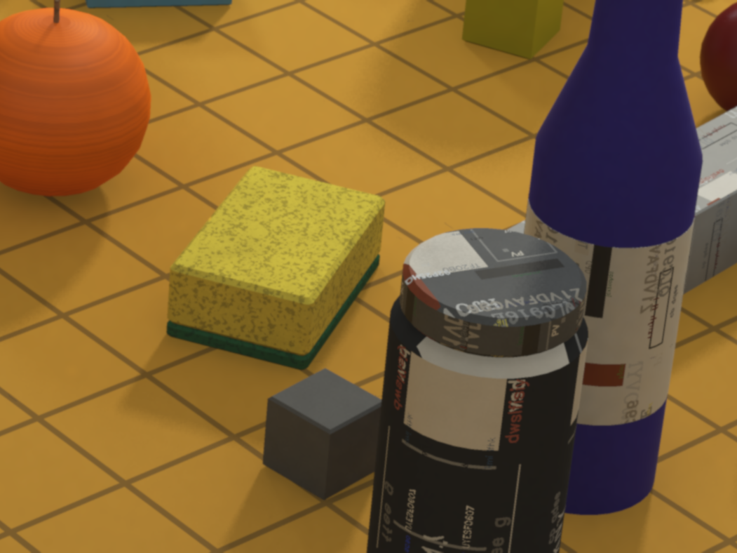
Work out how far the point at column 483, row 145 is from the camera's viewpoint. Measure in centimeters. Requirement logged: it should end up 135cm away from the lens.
148.9cm
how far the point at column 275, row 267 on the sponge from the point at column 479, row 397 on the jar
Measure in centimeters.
24.8cm
